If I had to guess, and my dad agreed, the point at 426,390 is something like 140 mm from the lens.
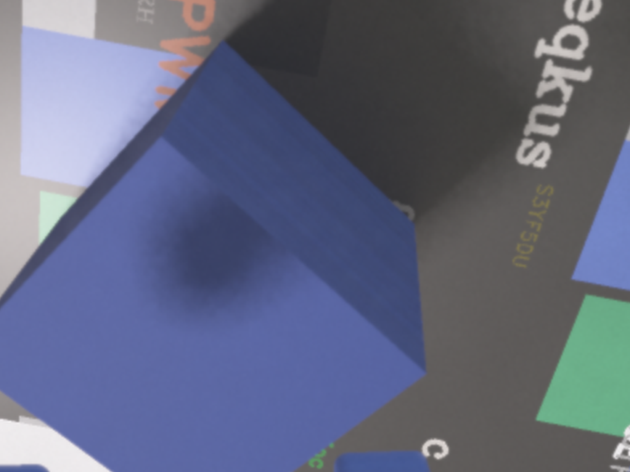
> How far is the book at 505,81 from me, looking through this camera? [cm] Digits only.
14.4
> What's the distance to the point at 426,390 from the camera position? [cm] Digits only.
17.2
